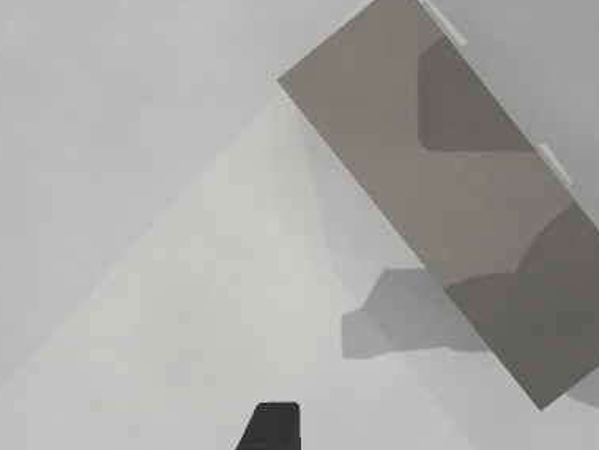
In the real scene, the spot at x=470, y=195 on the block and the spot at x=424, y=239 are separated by 1.8 cm, point to point.
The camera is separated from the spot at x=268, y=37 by 20.7 cm.
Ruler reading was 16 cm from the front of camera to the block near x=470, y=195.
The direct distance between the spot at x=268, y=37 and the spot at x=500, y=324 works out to 12.2 cm.
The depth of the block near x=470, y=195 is 16 cm.
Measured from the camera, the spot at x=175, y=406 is 21.4 cm away.
